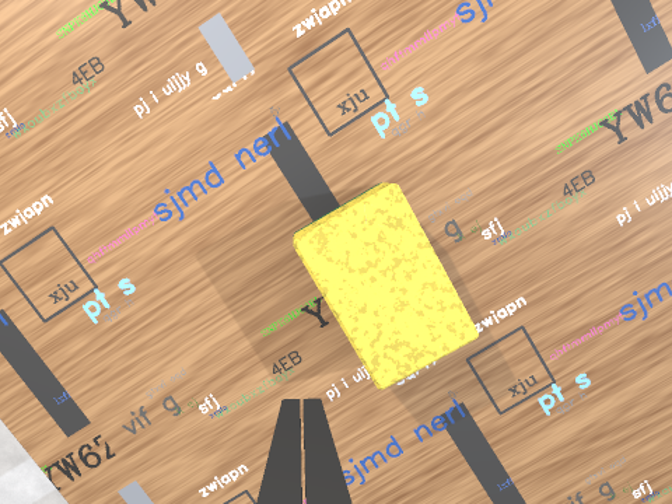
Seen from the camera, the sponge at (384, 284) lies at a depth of 0.236 m.
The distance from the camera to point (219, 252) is 0.264 m.
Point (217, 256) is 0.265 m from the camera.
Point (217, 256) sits 0.265 m from the camera.
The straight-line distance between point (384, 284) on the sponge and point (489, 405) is 0.12 m.
